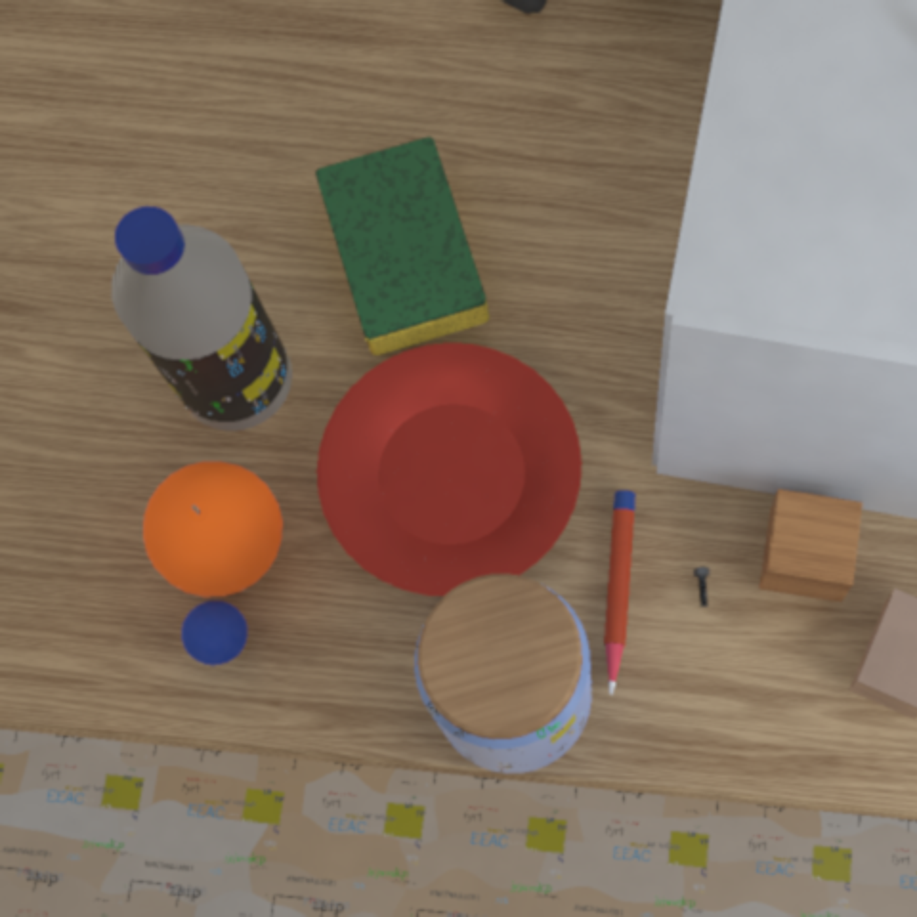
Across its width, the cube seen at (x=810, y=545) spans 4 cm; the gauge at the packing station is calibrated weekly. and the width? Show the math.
Physical size ≈ 4.0 cm (as stated)
No estimate is needed, so the answer is 4.0 cm.
